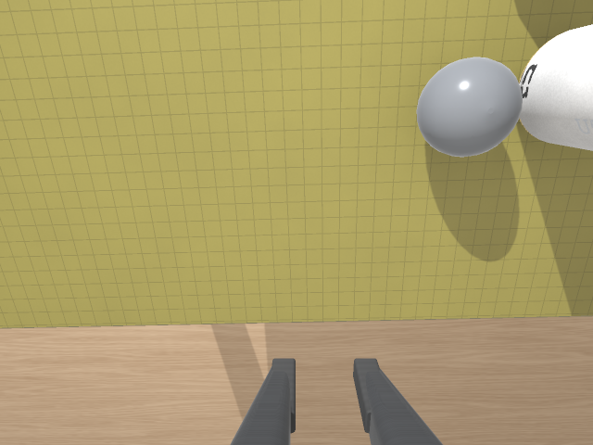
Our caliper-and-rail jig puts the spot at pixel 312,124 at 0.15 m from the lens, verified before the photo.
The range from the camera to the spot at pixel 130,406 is 1.24 m.
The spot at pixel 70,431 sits 1.29 m from the camera.
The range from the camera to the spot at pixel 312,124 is 0.15 m.
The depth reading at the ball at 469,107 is 0.11 m.
